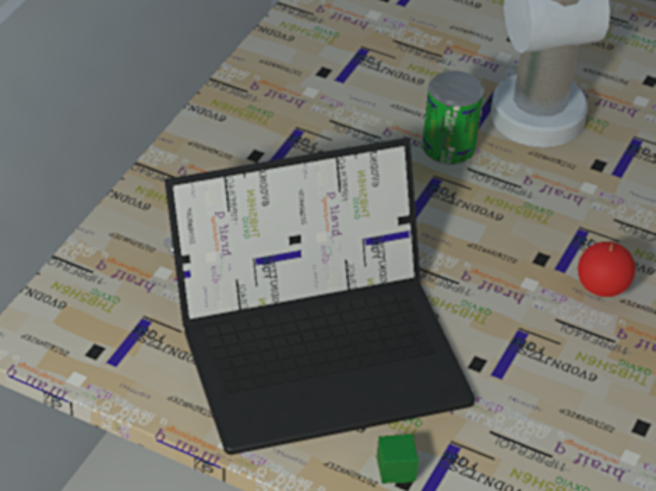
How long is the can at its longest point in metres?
0.13 meters
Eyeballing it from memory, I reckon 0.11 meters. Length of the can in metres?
0.13 meters
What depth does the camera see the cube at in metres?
2.01 meters
